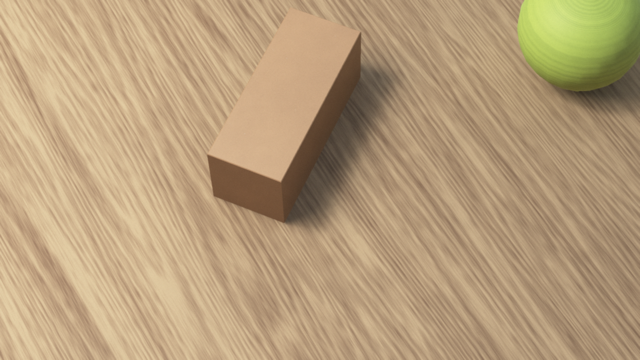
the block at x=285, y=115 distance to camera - 78.8 centimeters
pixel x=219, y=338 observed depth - 77 centimeters
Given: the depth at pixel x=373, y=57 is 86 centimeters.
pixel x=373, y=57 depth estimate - 86 centimeters
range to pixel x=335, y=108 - 82 centimeters
